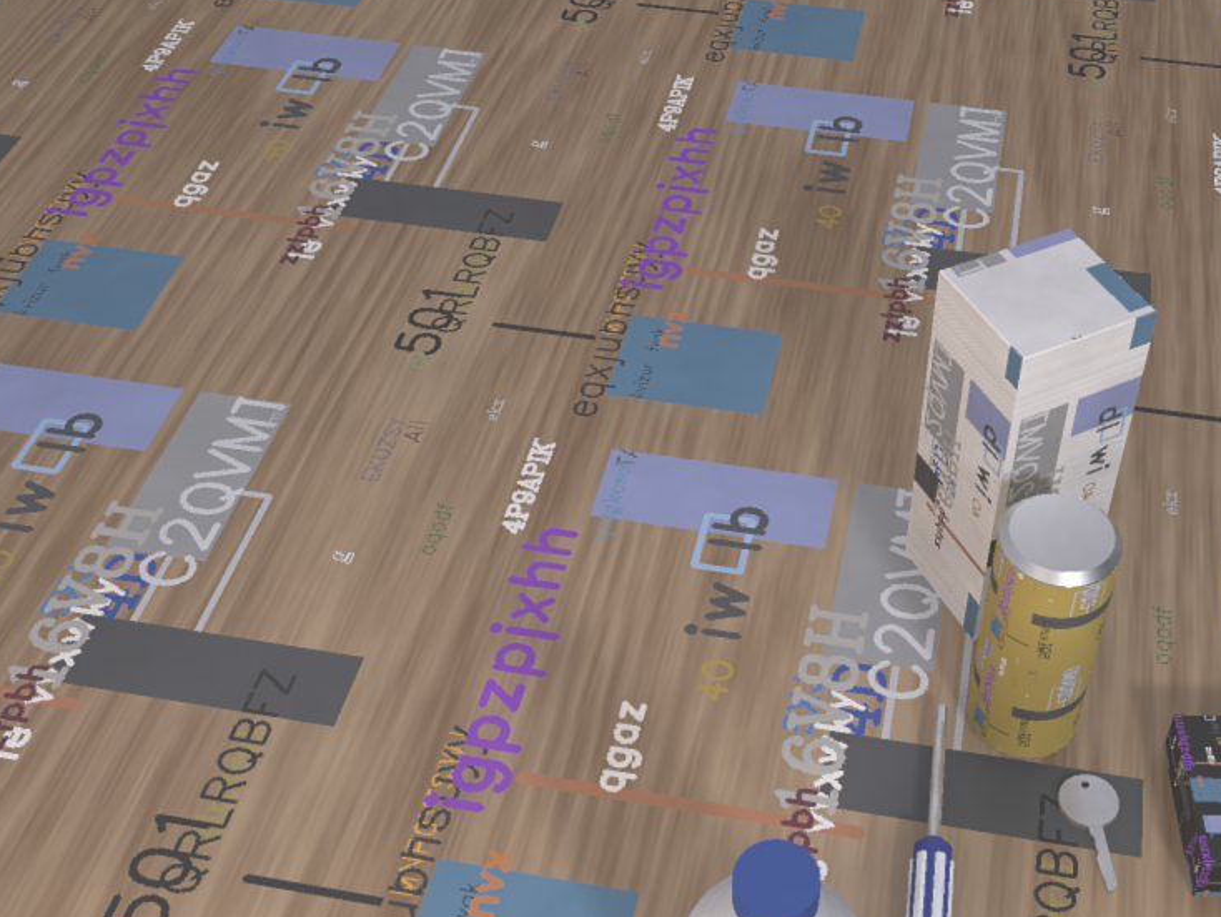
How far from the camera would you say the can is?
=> 695 millimetres
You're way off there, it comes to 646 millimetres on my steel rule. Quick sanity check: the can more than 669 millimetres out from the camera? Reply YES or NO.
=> NO
